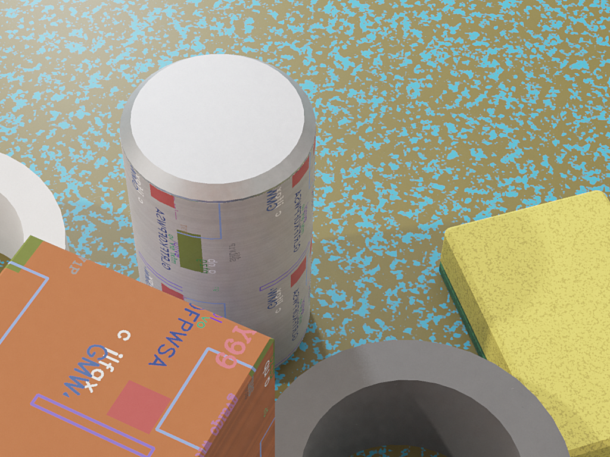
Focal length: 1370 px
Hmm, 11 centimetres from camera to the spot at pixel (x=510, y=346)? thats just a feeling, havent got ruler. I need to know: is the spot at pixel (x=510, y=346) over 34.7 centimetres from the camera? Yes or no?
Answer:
yes
